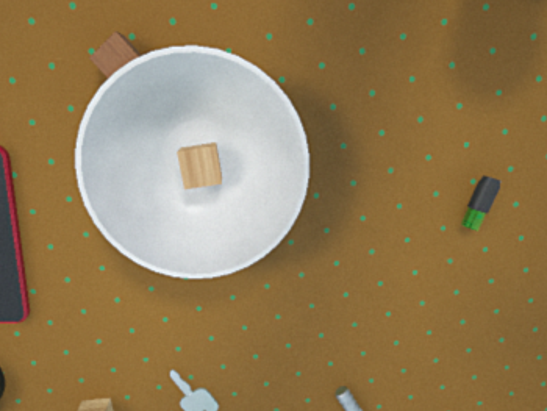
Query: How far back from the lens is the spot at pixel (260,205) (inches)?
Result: 12.6 inches
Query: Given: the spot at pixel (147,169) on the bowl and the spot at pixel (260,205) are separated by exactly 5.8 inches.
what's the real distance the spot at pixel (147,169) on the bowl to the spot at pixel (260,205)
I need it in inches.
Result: 5.8 inches
